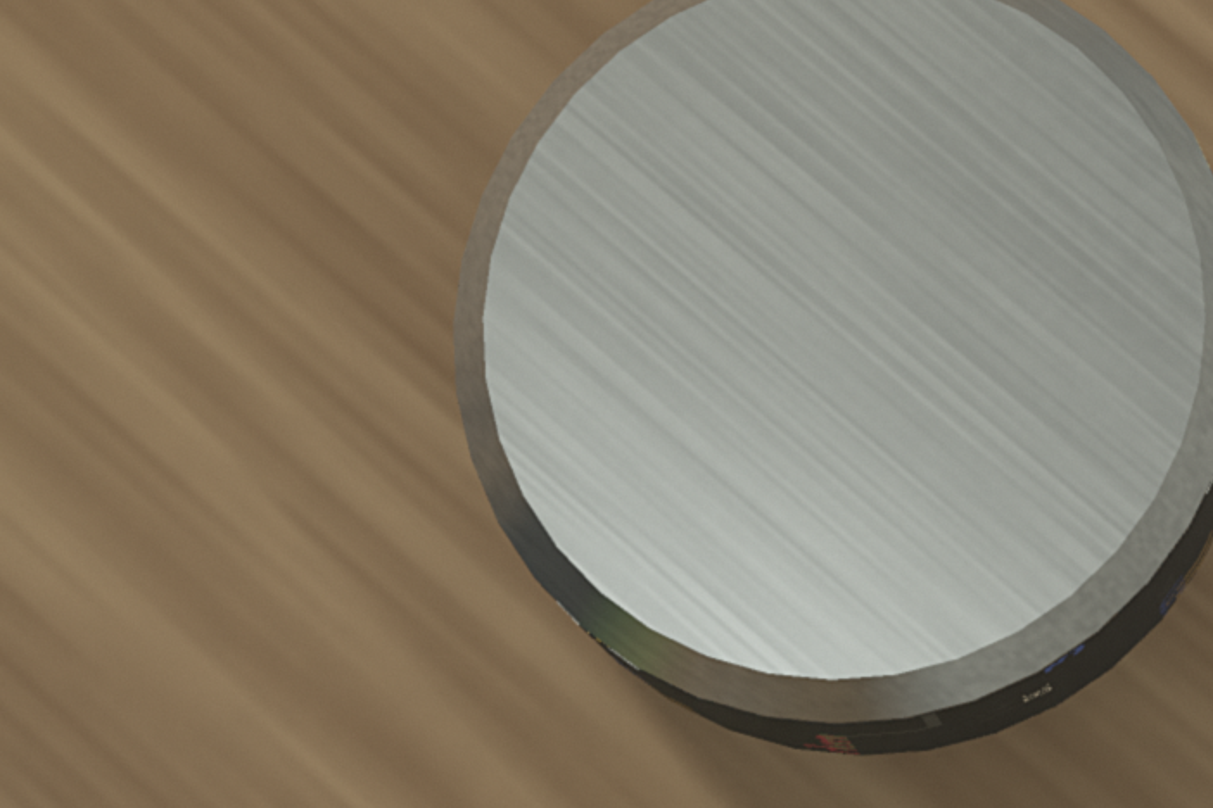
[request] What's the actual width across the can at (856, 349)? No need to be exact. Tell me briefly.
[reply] The span of the can at (856, 349) from edge to edge is 9 cm.
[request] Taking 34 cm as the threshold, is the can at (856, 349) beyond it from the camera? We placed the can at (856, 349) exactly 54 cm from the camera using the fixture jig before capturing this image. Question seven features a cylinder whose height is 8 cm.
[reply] yes
